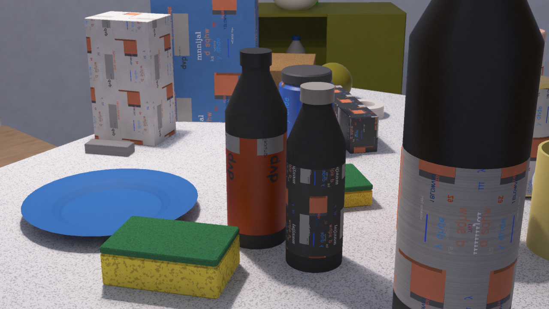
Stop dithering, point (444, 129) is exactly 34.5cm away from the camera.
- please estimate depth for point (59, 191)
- 60cm.
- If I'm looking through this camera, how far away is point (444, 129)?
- 34.5cm.
